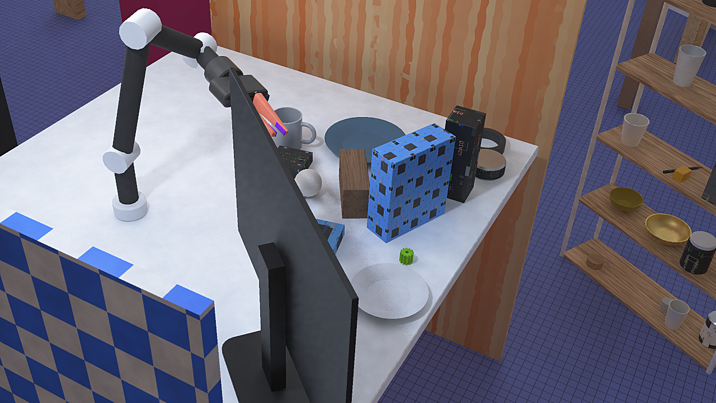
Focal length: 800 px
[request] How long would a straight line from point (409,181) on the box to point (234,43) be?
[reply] about 101.8 cm
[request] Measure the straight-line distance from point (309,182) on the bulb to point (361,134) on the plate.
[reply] about 28.7 cm
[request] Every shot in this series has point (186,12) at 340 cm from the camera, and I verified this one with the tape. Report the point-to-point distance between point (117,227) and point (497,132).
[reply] about 90.3 cm
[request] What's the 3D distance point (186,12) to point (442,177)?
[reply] about 213.7 cm
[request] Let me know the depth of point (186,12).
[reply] 340 cm
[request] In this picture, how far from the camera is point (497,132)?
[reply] about 191.6 cm
